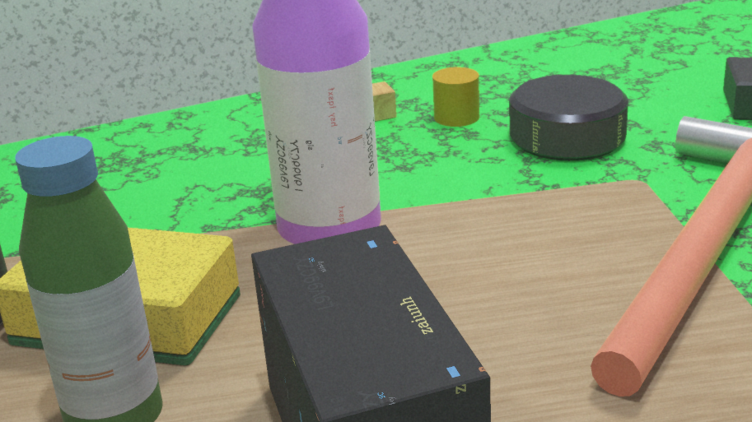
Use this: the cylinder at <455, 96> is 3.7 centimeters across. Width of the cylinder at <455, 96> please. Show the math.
Real span = 3.7 cm (as stated)
Answer: 3.7 cm
